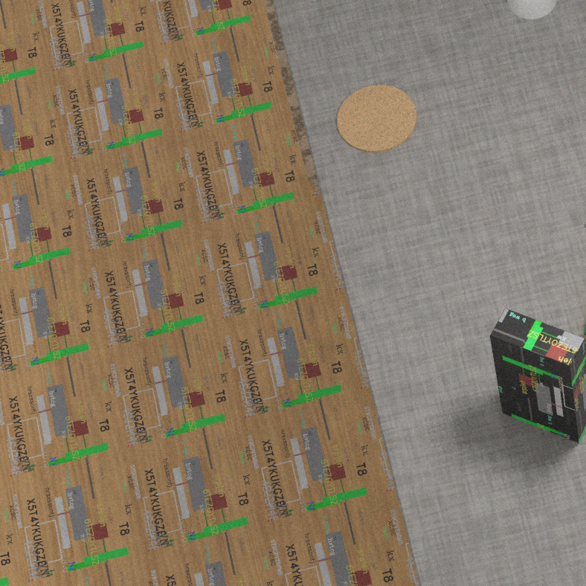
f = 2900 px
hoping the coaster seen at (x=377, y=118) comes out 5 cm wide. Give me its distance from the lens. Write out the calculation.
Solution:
Physical span ≈ 9.4 cm
Edges: (338, 128), (415, 109)
Span in the image = sqrt((415 - 338)^2 + (128 - 109)^2) = 79 px
Depth = focal length * physical span / span in the image = 2900 * 9.4 / 79 = 345.1 cm
